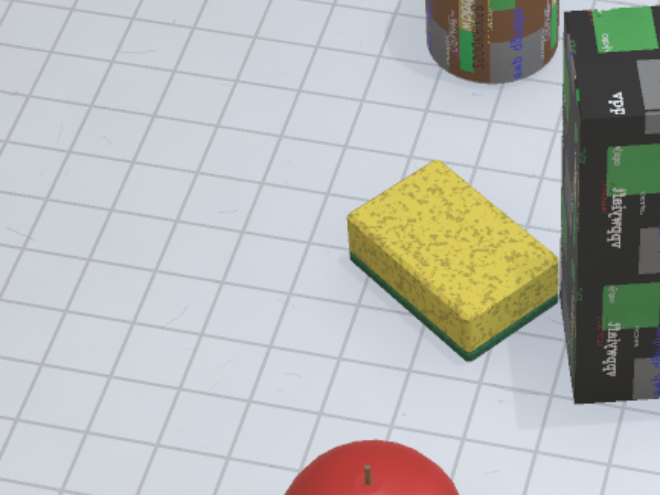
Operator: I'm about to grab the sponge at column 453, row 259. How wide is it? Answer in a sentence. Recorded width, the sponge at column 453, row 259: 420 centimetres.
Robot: Roughly 6.2 centimetres. The 420 centimetres figure must have the wrong number or unit.
